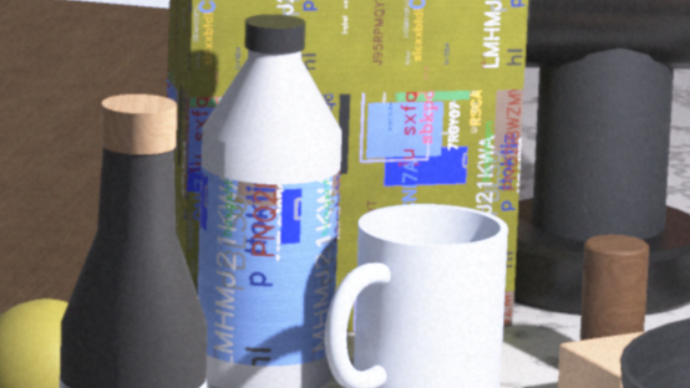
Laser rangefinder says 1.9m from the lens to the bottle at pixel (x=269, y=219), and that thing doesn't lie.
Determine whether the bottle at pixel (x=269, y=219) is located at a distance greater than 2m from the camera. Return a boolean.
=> False
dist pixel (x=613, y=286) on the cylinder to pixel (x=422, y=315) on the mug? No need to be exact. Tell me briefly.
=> As the crow flies, pixel (x=613, y=286) on the cylinder to pixel (x=422, y=315) on the mug is 0.1m.
